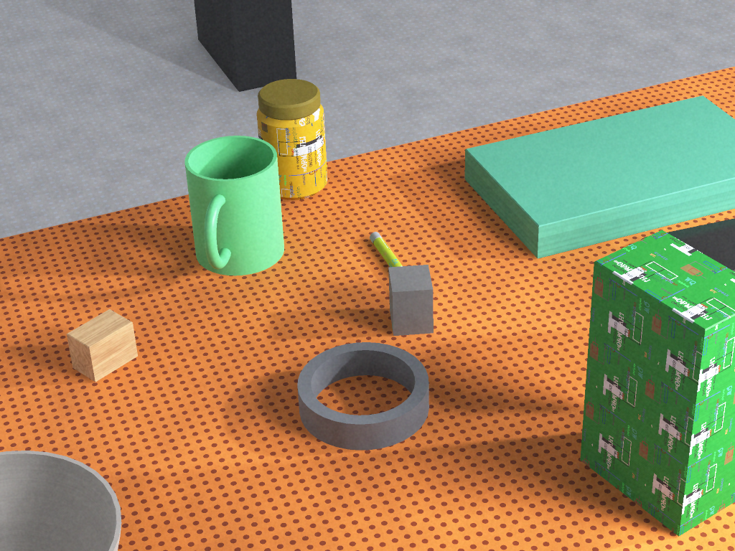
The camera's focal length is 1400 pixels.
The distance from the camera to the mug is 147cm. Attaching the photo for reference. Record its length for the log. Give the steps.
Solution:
Depth ≈ 147.0 cm, as given
Endpoints: (228, 136), (243, 275)
Apparent size = sqrt((243 - 228)^2 + (275 - 136)^2) = 140 px
Physical size = depth * apparent size / focal length = 147.0 * 140 / 1400 = 14.7 cm
